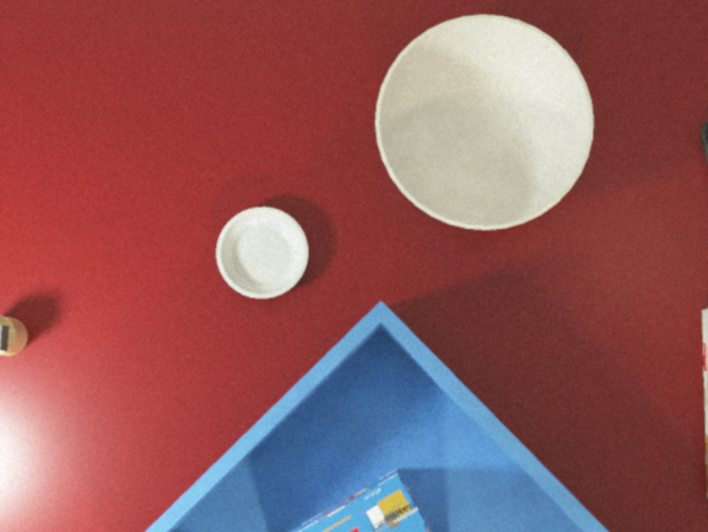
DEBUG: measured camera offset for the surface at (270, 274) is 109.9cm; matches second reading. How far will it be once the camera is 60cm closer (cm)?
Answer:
49.9cm
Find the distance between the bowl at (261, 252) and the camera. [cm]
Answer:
110.1cm
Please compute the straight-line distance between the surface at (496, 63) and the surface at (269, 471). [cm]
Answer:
39.3cm
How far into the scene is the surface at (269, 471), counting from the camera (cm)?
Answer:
108.3cm
